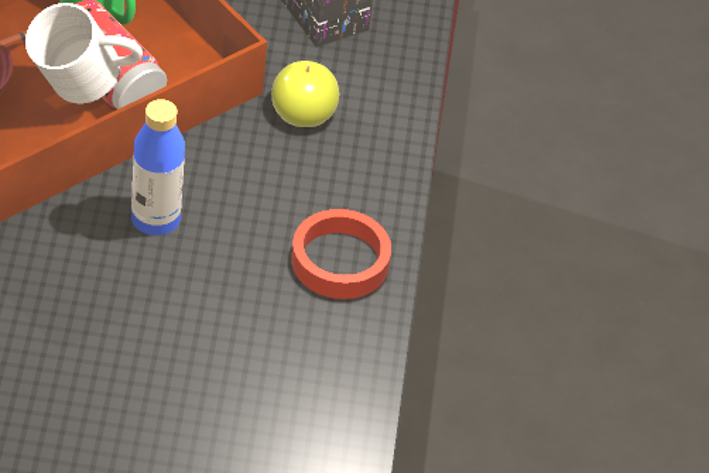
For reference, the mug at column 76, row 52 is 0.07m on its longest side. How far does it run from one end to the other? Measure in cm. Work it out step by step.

Actual size = 7.0 cm (your figure)
So the length is 7.0 cm.
